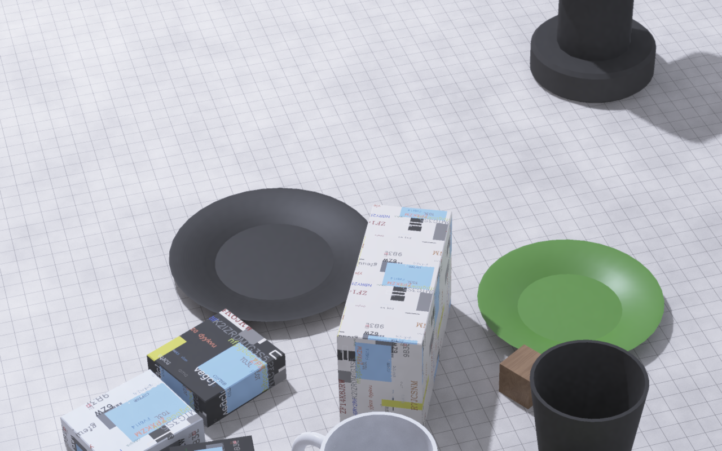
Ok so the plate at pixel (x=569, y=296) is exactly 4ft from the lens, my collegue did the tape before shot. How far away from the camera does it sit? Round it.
The plate at pixel (x=569, y=296) sits 4ft from the camera.

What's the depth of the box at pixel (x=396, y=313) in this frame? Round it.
The camera sees the box at pixel (x=396, y=313) at a depth of 4ft.

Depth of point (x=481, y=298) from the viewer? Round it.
The range from the camera to point (x=481, y=298) is 4ft.

